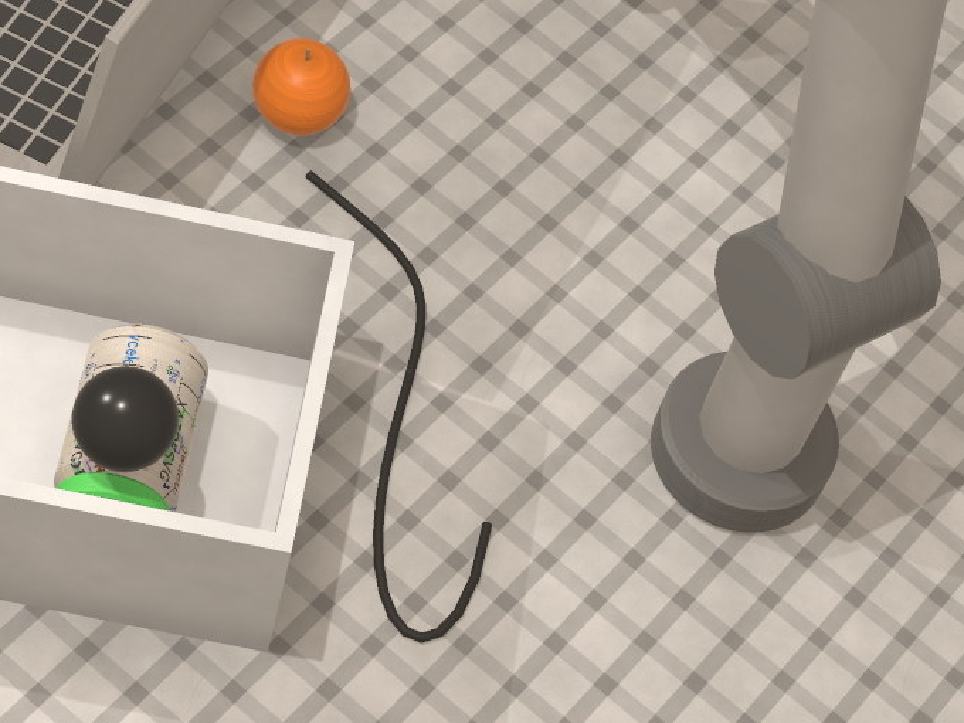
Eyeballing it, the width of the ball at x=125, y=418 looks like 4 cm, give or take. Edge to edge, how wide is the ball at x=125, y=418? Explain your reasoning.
Distance ≈ 139.4 cm
Endpoints: (71, 418), (177, 418)
Size in the image = 177 − 71 = 106 px
Focal length ≈ 2640 px
Actual size = distance × size in the image ÷ focal length = 139.4 × 106 ÷ 2640 = 5.6 cm
